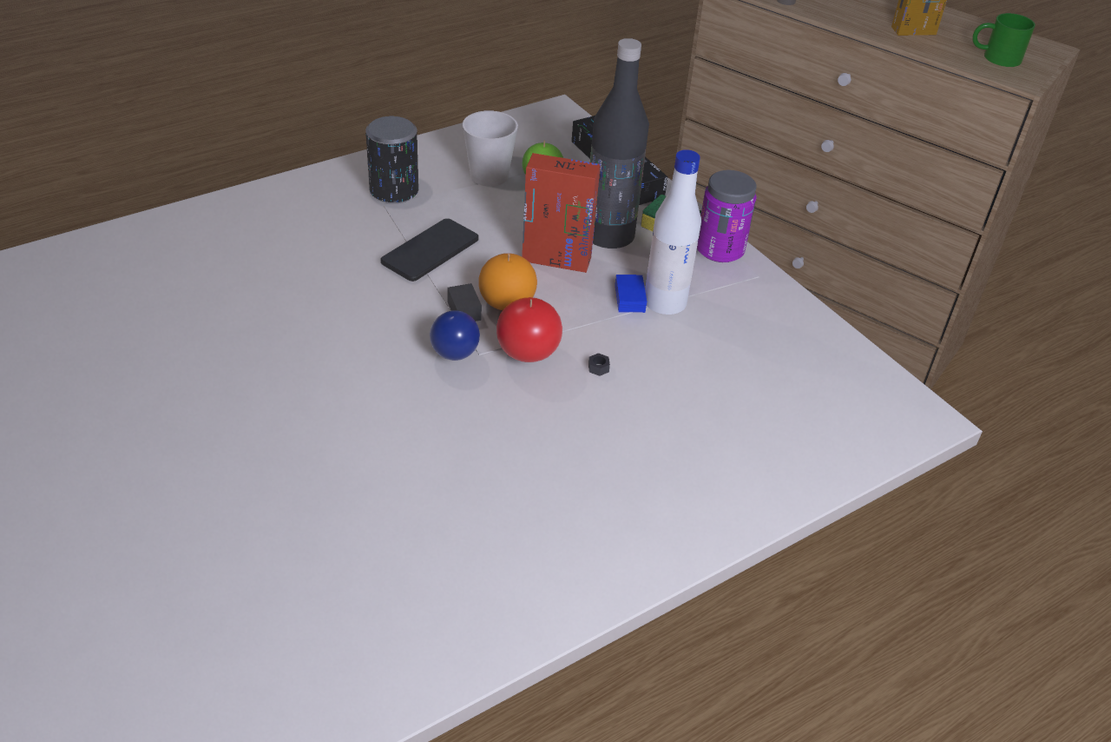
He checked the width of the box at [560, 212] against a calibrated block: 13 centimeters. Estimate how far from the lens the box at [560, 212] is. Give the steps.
Real size ≈ 13.0 cm, as given
Opposite edges: (524, 209), (594, 216)
Size in the image = √((594 - 524)² + (216 - 209)²) = 70 px
Focal length ≈ 1130 px
Depth = focal length · real size / size in the image = 1130 · 13.0 / 70 = 209.9 cm
